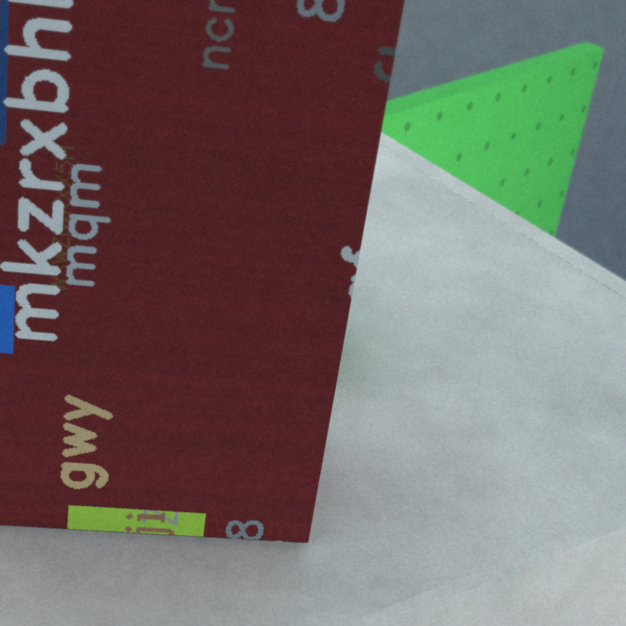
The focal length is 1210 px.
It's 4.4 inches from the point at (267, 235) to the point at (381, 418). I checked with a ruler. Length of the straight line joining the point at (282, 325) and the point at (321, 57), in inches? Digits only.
2.4

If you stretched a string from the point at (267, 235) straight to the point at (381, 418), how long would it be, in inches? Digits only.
4.4

